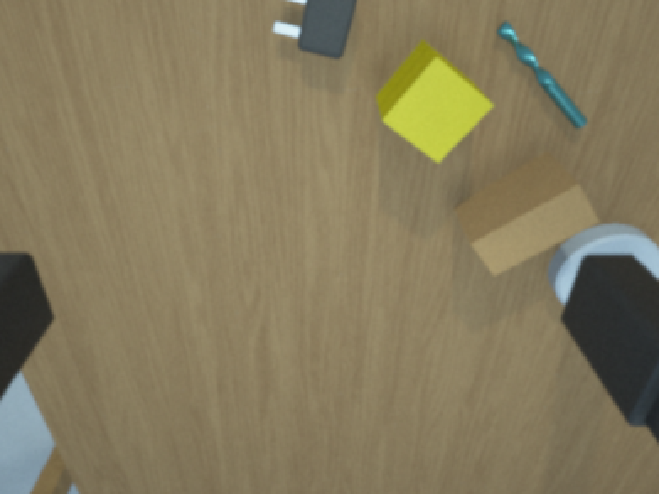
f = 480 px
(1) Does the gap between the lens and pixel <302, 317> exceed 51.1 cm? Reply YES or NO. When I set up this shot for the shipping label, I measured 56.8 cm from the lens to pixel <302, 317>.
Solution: YES
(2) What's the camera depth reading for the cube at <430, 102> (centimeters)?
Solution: 35.9 cm
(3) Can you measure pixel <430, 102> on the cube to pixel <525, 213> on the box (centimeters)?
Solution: 13 cm
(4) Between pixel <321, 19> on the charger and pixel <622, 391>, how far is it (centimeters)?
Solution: 33.7 cm
